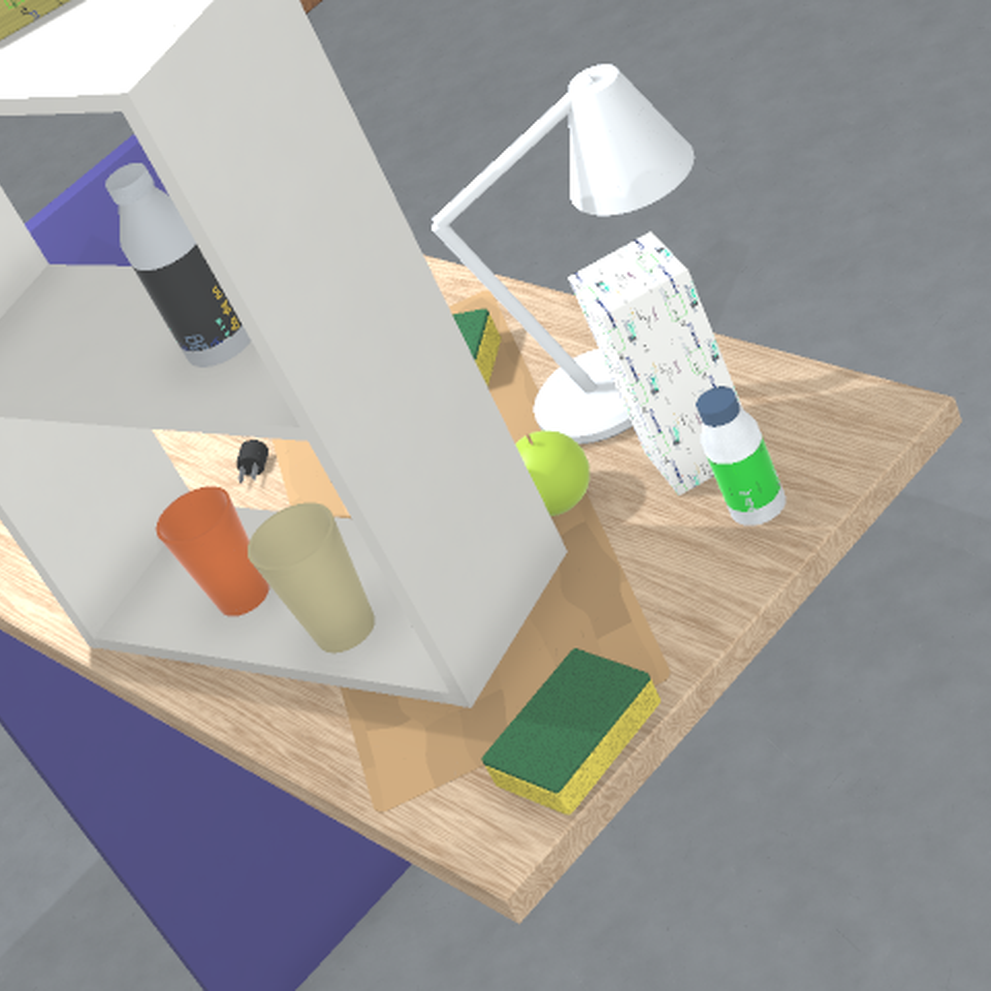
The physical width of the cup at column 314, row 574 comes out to 6 cm.
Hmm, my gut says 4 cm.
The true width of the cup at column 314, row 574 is 6 cm.
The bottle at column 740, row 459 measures 4 cm across.
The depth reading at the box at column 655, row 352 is 164 cm.
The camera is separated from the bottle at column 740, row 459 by 162 cm.
